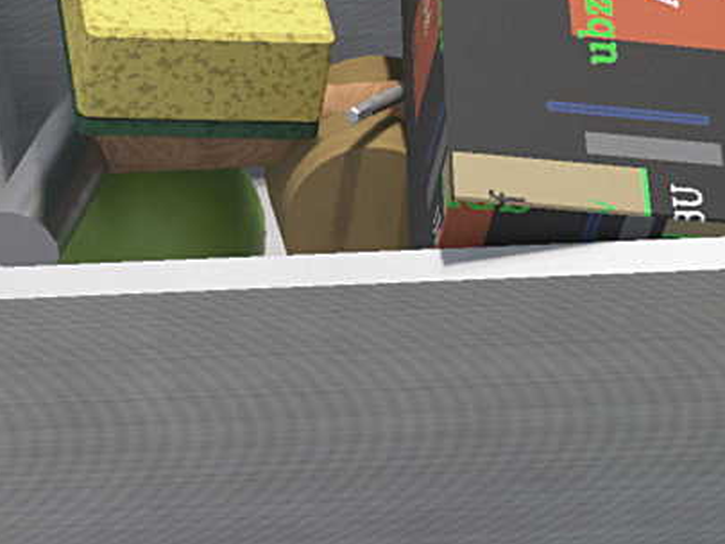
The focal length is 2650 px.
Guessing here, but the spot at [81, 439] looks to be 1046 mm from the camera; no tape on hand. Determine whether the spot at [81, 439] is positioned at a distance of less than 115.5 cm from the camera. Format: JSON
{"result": true}
